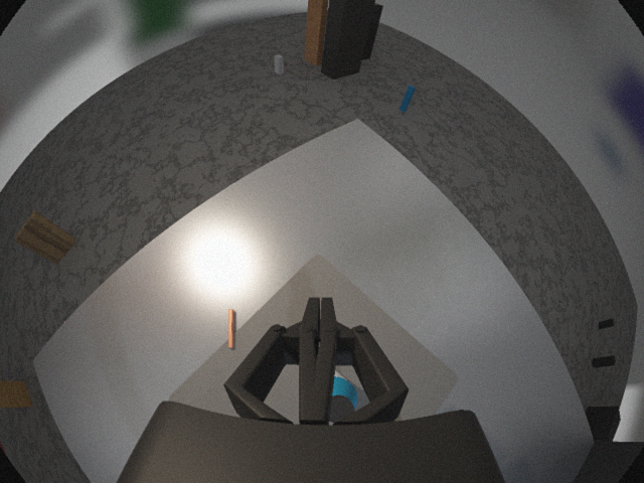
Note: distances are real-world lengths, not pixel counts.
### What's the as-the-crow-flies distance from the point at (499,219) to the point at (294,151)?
about 180.1 centimeters

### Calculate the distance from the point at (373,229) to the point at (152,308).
about 43.9 centimeters

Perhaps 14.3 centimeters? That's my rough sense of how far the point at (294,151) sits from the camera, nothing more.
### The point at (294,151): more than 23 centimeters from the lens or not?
yes

